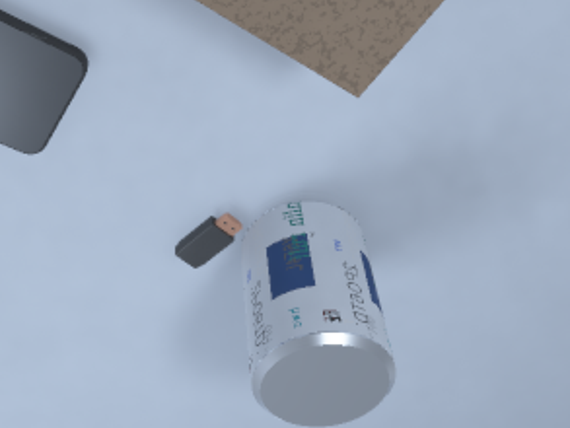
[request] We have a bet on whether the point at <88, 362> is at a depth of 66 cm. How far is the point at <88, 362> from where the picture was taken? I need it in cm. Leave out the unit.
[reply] 56.7
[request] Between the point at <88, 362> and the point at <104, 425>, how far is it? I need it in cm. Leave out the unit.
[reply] 7
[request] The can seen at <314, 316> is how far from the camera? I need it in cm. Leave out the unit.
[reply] 41.9
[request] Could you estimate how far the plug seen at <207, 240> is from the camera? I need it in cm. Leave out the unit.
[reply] 49.4
